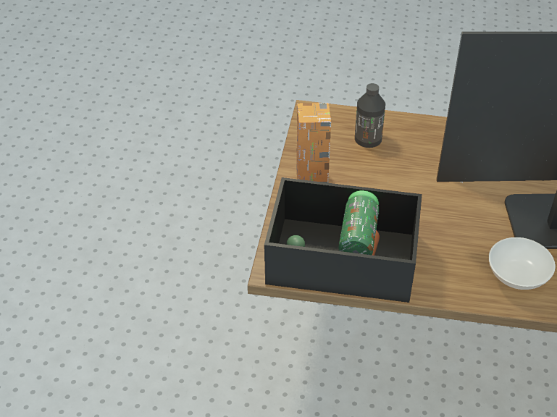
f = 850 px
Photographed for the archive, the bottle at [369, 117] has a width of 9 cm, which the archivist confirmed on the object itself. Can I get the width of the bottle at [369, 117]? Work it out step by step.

Real size = 9.0 cm (given)
Answer: 9.0 cm
